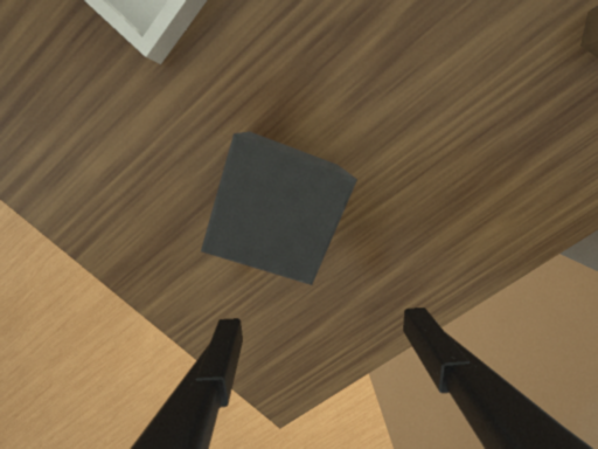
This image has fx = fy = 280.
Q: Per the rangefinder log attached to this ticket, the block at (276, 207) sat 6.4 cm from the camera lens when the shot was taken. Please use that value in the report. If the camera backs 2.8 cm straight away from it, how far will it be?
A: Going by the figure you gave, it's 9.2 cm.
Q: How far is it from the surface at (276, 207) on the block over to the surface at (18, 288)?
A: It comes to 95.3 cm.
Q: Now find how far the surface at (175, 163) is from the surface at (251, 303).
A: Straight line: 5.5 cm.
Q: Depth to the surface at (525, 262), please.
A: That's 10.4 cm.
